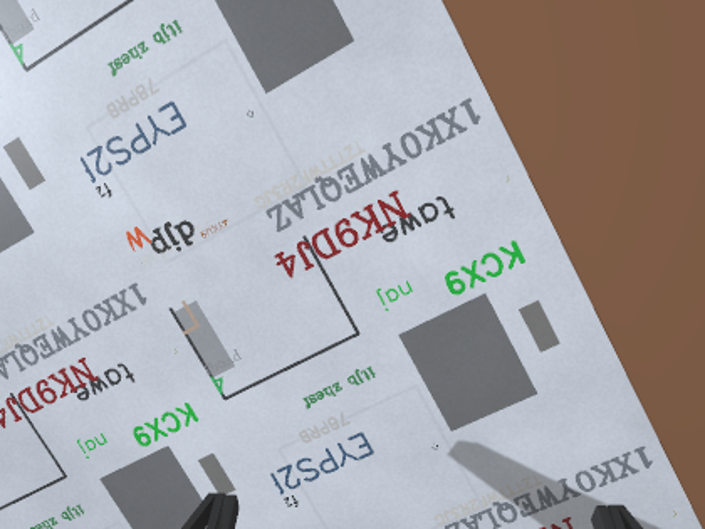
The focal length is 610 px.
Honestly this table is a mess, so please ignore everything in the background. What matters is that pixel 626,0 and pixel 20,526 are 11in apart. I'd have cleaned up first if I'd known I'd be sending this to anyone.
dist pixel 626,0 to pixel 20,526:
11in
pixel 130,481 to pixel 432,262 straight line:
5in
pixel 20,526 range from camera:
9in
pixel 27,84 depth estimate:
8in
